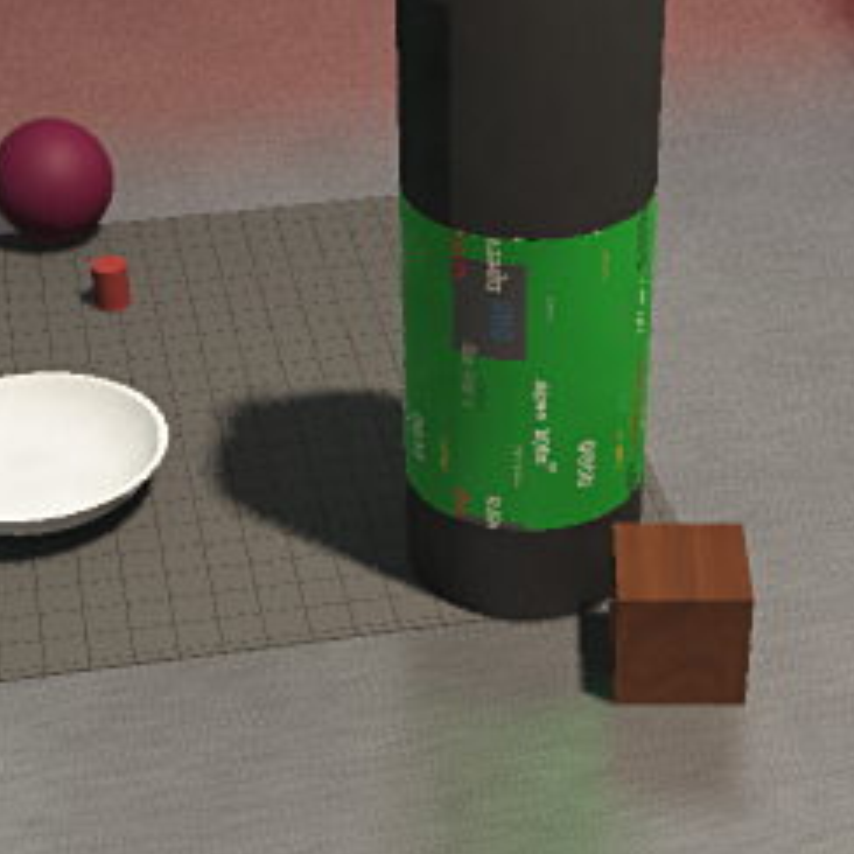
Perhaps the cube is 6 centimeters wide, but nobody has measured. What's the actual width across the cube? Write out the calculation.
Distance ≈ 80.5 cm
Opposite edges: (610, 614), (750, 614)
Span in pixels = 750 - 610 = 140 px
Focal length ≈ 2370 px
Actual span = distance * span in pixels / focal length = 80.5 * 140 / 2370 = 4.8 cm
